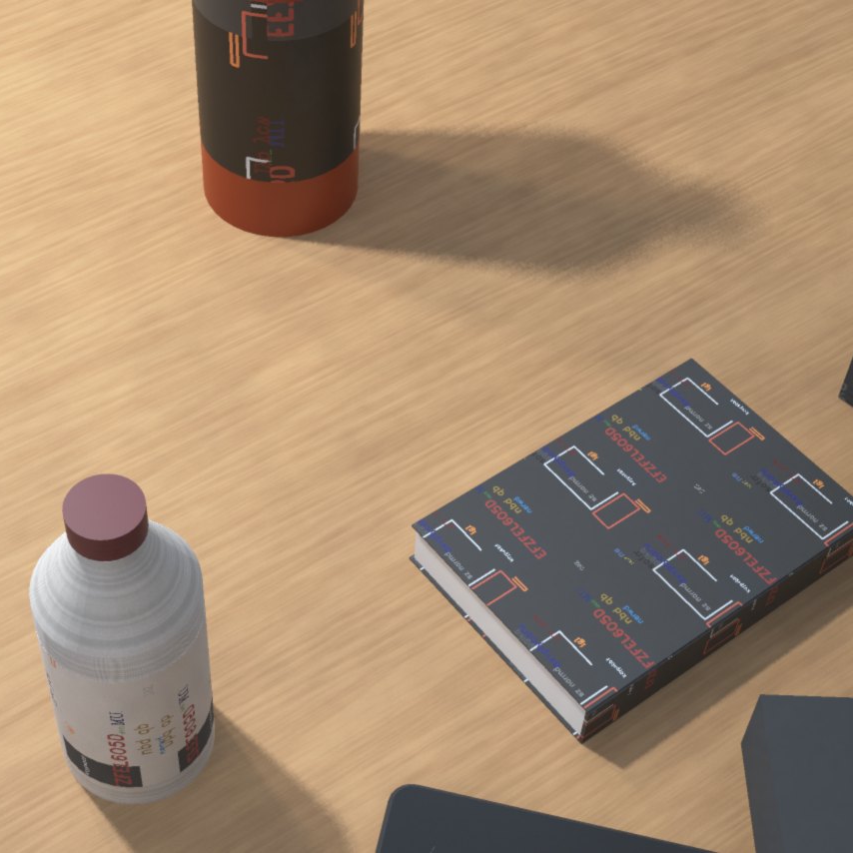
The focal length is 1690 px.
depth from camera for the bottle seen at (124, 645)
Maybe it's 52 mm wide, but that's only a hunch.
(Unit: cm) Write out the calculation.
True span ≈ 6.3 cm
Edge pixels: (42, 656), (205, 621)
Span in the image = √((205 - 42)² + (656 - 621)²) = 167 px
Distance = focal length × true span / span in the image = 1690 × 6.3 / 167 = 63.8 cm
